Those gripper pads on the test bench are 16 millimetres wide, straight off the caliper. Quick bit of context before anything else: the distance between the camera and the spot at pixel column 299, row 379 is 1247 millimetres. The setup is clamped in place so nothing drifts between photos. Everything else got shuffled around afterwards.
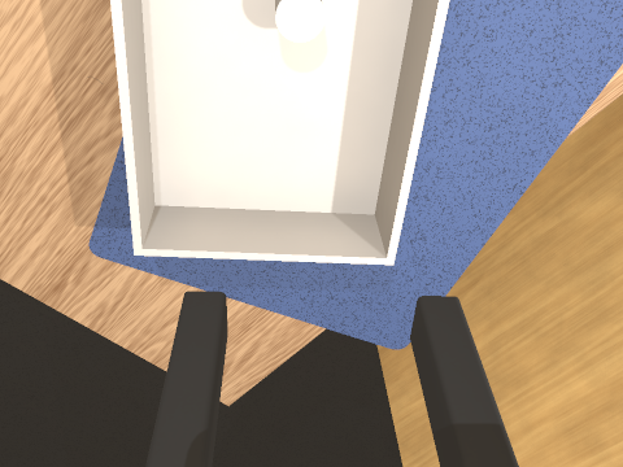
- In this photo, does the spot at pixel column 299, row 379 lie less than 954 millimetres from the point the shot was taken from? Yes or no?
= no
